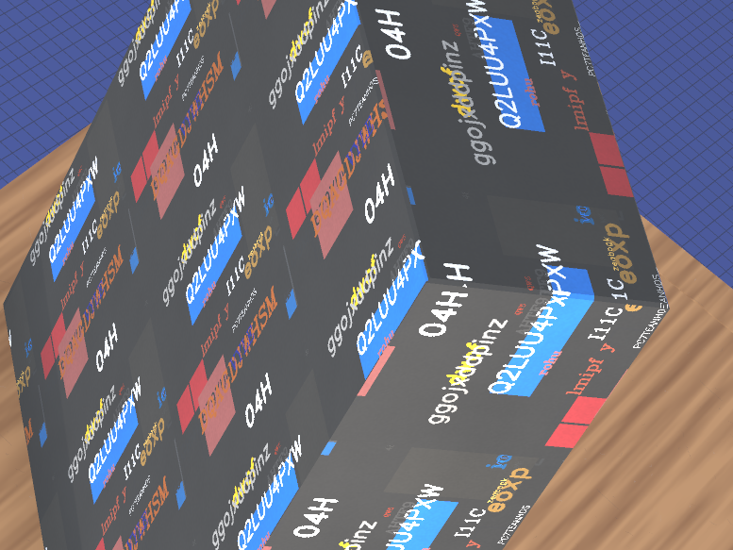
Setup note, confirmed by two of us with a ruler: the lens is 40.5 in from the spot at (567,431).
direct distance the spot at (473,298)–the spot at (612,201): 2.5 in.
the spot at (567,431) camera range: 40.5 in.
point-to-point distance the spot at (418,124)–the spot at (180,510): 6.9 in.
